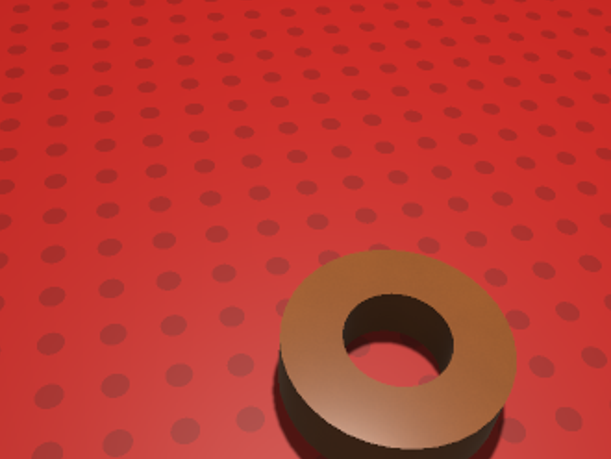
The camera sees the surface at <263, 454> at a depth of 19.4 centimeters.
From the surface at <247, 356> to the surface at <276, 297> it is 2.5 centimeters.
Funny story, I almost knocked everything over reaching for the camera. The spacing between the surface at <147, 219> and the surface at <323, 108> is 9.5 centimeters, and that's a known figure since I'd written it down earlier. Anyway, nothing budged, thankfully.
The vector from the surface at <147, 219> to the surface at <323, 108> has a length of 9.5 centimeters.
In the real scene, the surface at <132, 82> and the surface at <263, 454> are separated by 18.3 centimeters, point to point.
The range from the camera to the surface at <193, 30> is 34.1 centimeters.
